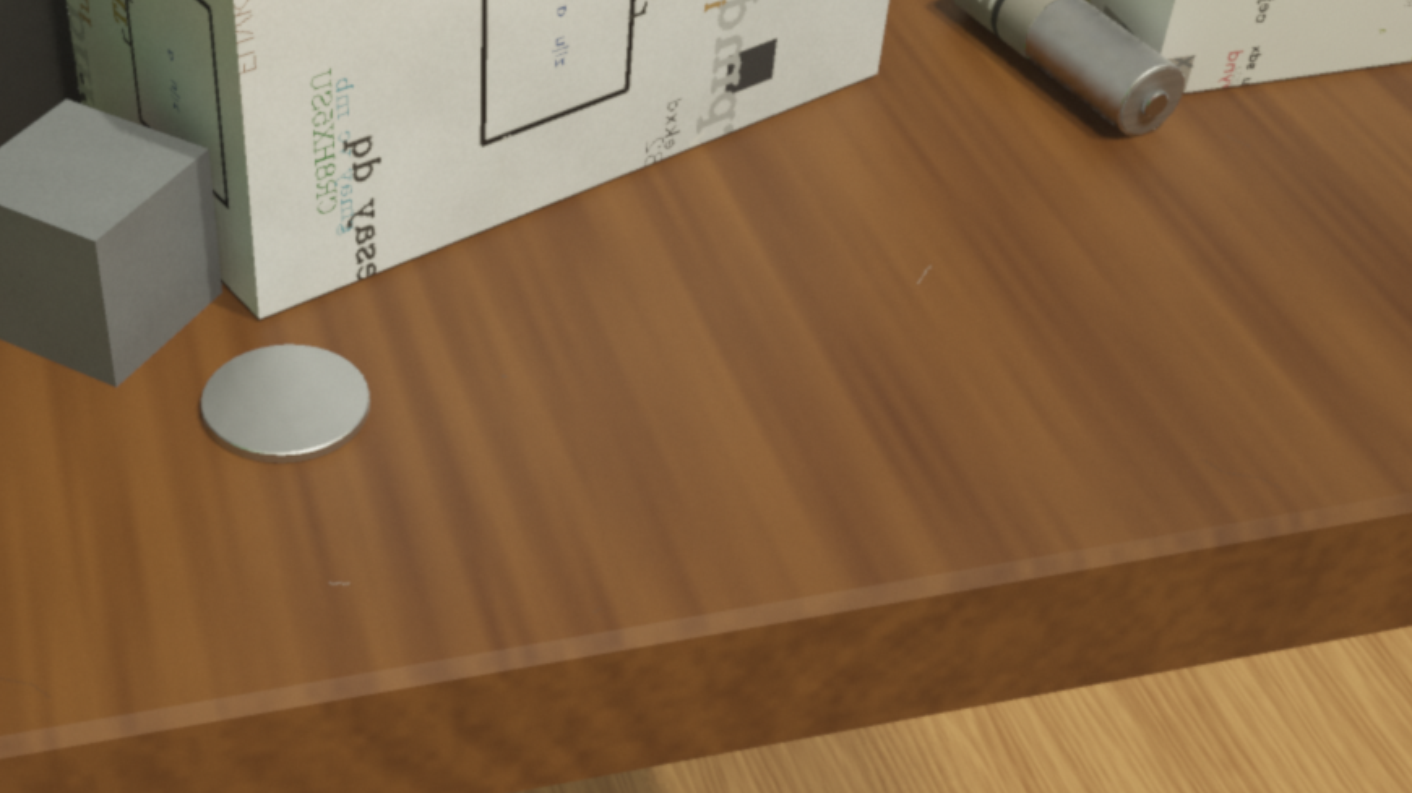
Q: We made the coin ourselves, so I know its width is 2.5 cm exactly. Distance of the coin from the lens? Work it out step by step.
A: True size = 2.5 cm (your figure)
Endpoints: (202, 403), (369, 403)
Size in pixels = 369 − 202 = 167 px
Focal length ≈ 2010 px
Depth = focal length × true size / size in pixels = 2010 × 2.5 / 167 = 30.1 cm
